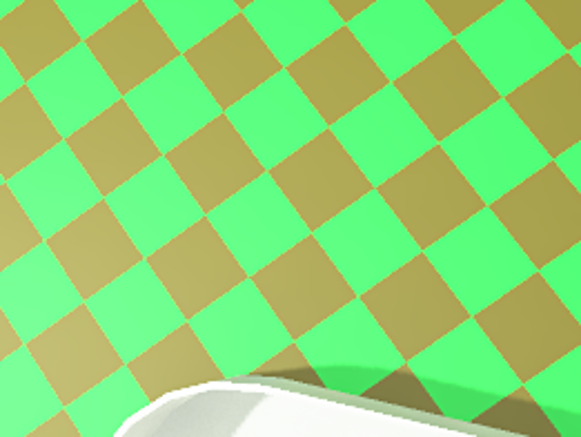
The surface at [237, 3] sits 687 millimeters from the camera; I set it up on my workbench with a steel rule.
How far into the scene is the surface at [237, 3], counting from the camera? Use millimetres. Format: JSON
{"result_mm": 687}
